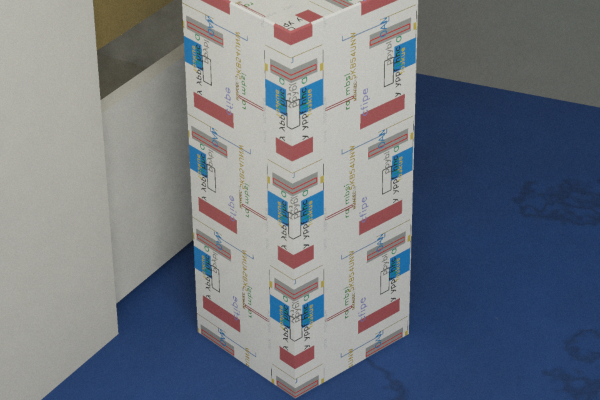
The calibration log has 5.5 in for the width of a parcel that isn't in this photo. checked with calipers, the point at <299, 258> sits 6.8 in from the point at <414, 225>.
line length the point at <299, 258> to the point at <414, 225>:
6.8 in
